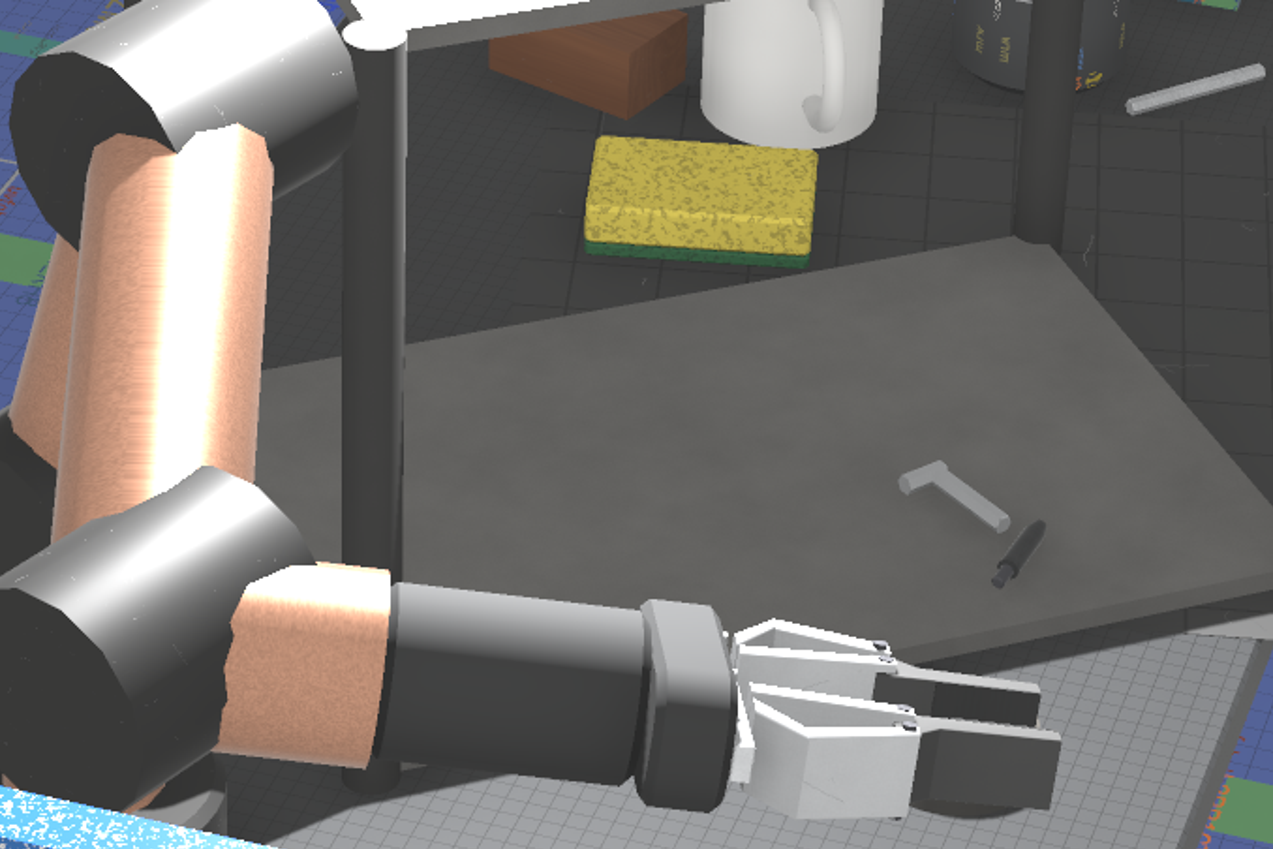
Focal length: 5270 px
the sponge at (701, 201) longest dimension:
0.1 meters
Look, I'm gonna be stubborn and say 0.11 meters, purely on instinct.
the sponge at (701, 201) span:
0.1 meters
